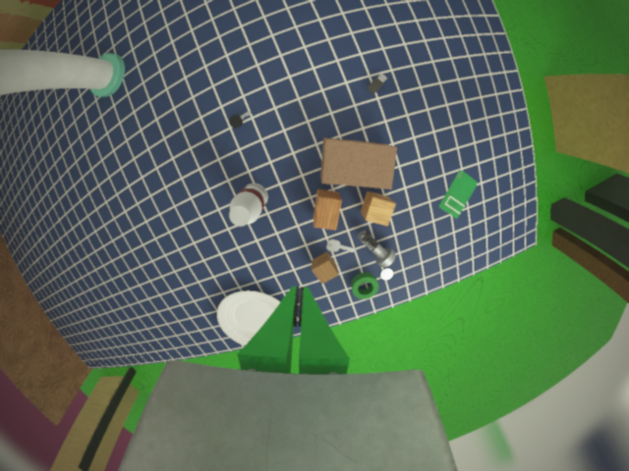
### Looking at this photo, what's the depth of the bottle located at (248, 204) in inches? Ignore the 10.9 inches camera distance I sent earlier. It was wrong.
14.4 inches

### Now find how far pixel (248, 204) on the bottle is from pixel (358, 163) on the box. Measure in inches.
6.7 inches

